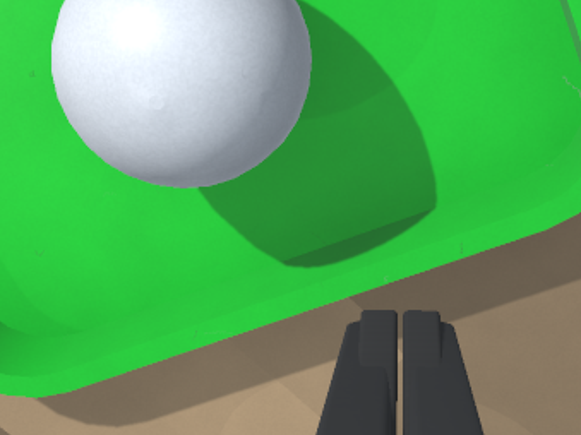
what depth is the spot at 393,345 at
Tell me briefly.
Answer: Looks like 13.3 centimeters.
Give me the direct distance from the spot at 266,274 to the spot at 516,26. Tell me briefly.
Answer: The distance is about 9.4 centimeters.
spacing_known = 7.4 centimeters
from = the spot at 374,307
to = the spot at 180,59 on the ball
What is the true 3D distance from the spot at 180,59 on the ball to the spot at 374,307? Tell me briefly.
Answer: 7.4 centimeters, as you mentioned.
